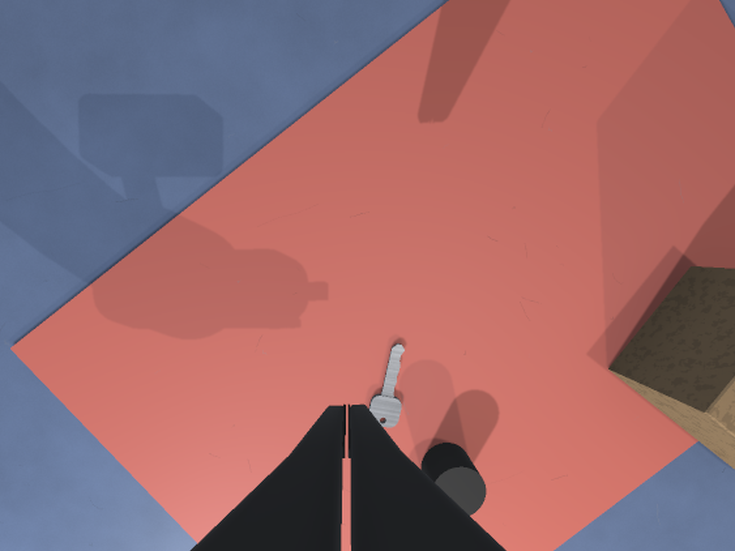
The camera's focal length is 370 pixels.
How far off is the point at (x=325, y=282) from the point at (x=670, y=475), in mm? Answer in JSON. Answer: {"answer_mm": 263}
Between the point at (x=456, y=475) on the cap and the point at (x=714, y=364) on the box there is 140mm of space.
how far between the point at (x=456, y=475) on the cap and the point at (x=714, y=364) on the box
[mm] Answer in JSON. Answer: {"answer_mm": 140}
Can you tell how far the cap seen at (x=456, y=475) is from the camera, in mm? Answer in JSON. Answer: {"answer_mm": 204}
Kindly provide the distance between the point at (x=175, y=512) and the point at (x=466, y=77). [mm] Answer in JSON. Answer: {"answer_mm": 309}
